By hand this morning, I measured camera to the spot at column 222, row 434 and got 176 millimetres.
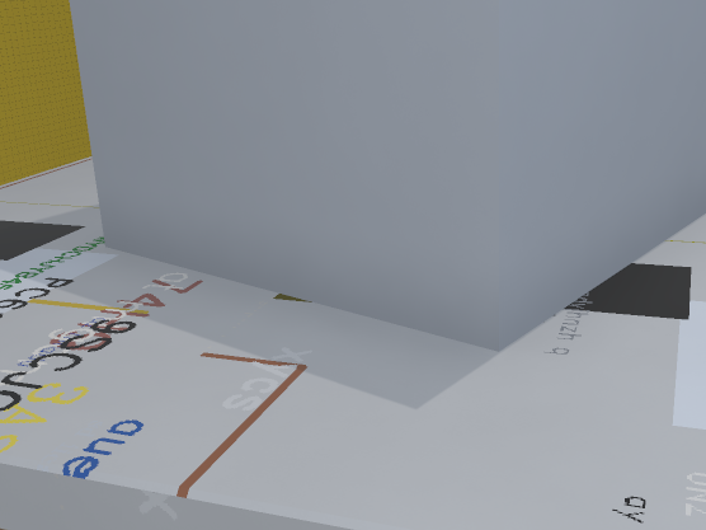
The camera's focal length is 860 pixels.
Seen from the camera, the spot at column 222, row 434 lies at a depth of 176 millimetres.
